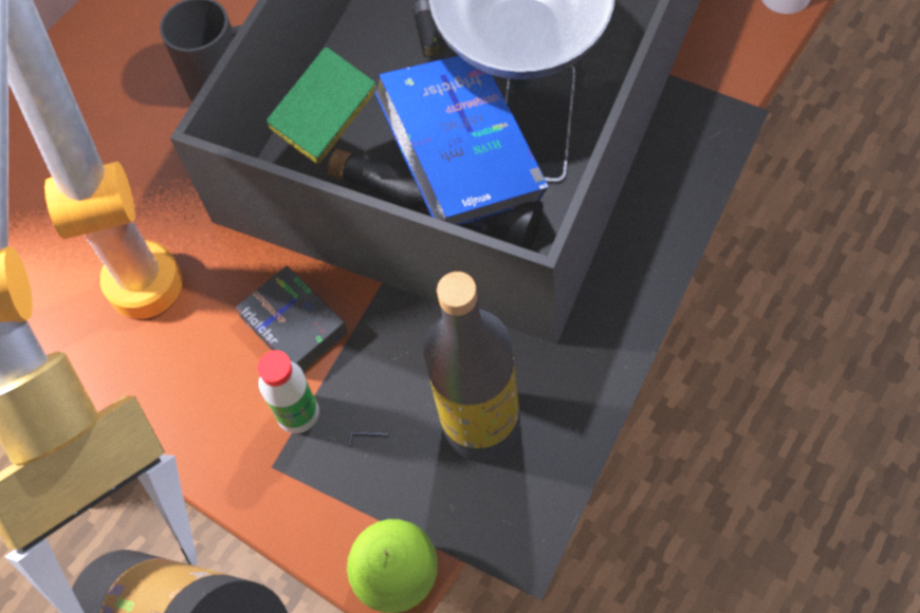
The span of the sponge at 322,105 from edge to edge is 0.07 meters.
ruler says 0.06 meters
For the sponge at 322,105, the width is 0.06 meters.
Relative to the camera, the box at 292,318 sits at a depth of 1.17 meters.
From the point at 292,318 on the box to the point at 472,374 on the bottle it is 0.26 meters.
